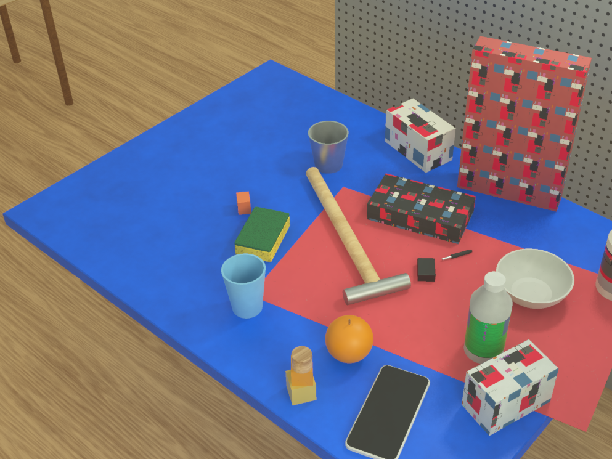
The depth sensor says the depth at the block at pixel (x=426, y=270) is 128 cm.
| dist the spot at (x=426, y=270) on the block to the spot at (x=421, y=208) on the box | 12 cm |
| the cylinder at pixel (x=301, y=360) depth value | 108 cm |
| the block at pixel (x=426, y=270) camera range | 128 cm |
